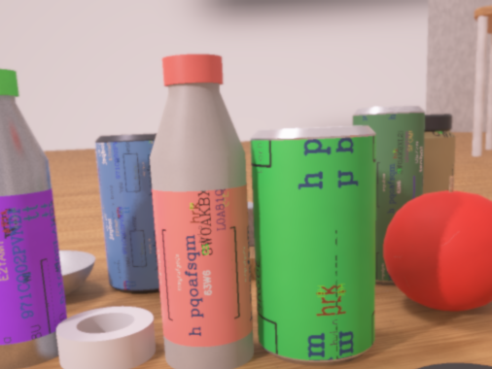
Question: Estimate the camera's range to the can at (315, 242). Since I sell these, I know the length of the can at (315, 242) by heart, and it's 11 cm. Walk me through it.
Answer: Real size = 11.0 cm, as given
Opposite edges: (312, 127), (321, 365)
Size in the image = √((321 - 312)² + (365 - 127)²) = 238 px
Focal length ≈ 520 px
Depth = focal length × real size / size in the image = 520 × 11.0 / 238 = 24.0 cm
